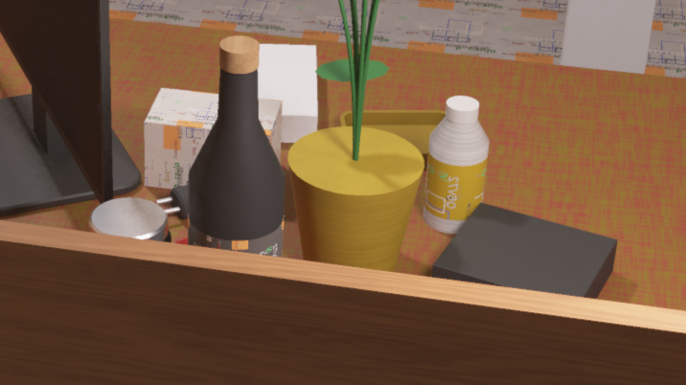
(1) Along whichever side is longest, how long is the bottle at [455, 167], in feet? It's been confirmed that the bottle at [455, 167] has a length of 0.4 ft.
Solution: 0.4
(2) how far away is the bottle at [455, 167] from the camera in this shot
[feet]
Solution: 4.5
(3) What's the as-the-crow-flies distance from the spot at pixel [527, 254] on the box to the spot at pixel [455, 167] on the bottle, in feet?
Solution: 0.3
